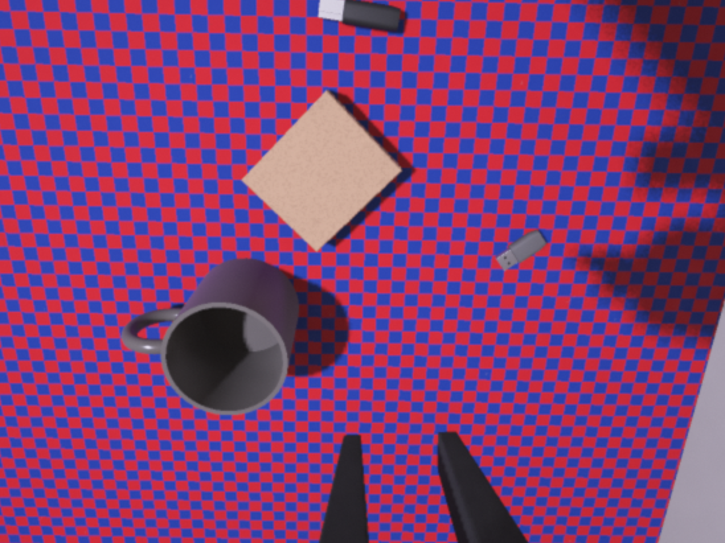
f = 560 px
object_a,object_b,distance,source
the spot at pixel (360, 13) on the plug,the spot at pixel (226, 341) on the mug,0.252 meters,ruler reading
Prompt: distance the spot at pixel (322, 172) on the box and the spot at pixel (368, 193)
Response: 0.033 meters

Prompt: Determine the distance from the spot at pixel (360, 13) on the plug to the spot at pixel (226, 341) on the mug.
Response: 0.252 meters

